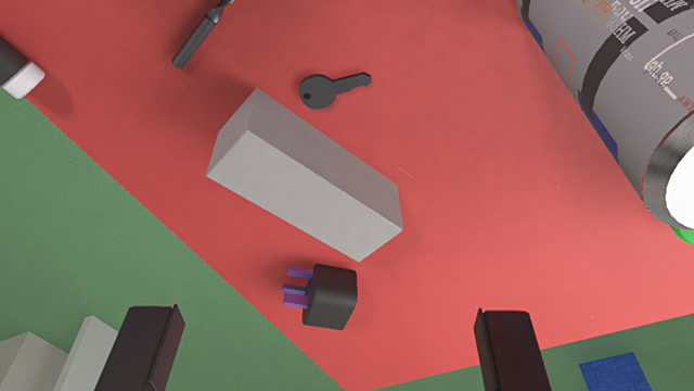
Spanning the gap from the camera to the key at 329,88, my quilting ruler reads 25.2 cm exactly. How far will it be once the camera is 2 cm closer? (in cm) 23.2
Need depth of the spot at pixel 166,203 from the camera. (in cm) 31
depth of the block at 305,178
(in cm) 24.6
